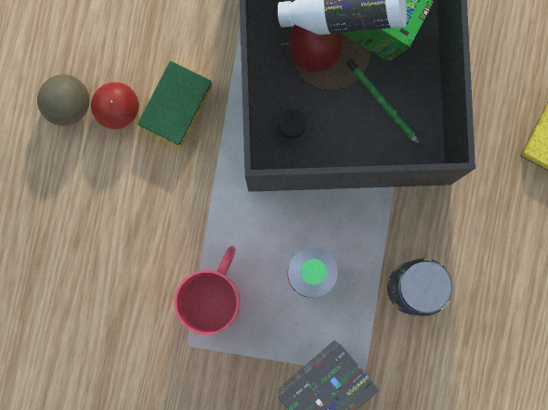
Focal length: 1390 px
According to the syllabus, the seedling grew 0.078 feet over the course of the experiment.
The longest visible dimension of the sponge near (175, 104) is 0.3 feet.
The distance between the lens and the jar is 5.3 feet.
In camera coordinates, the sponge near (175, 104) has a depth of 5.8 feet.
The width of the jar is 0.2 feet.
